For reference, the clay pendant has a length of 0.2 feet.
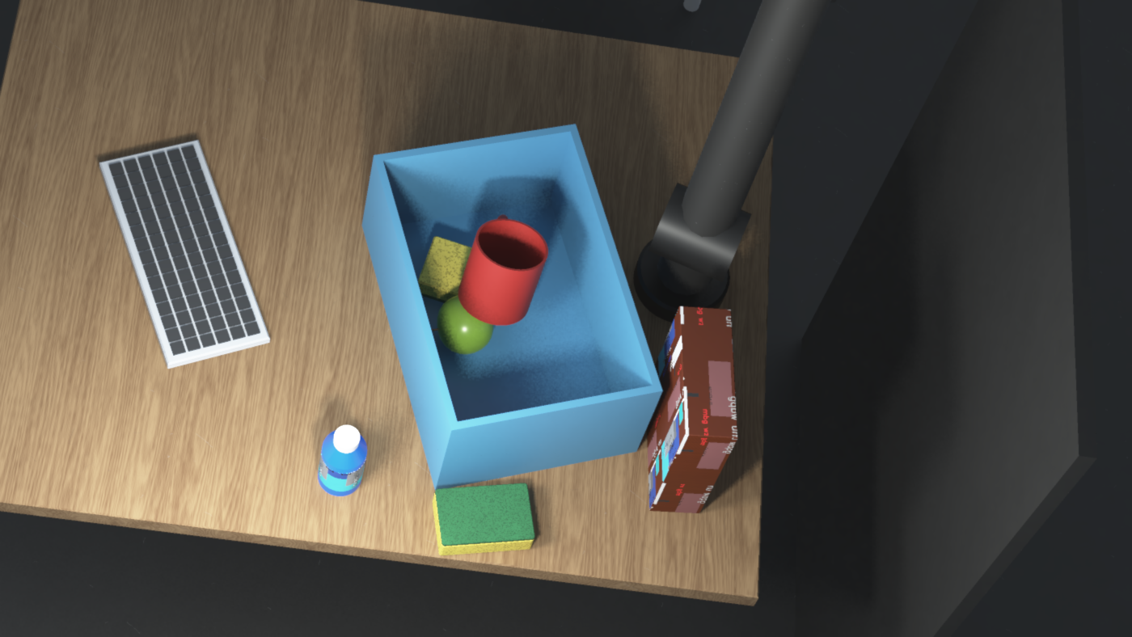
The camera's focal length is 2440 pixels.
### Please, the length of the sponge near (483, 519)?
0.4 feet

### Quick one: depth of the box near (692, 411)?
9.3 feet

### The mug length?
0.4 feet

